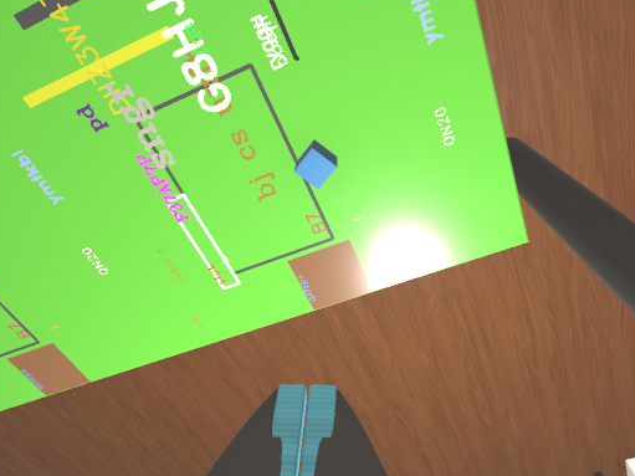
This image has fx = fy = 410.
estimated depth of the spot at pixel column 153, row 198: 16.1 inches
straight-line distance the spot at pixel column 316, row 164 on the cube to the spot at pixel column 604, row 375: 57.5 inches
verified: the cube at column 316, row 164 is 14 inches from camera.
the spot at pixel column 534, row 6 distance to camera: 32.7 inches
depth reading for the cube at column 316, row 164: 14 inches
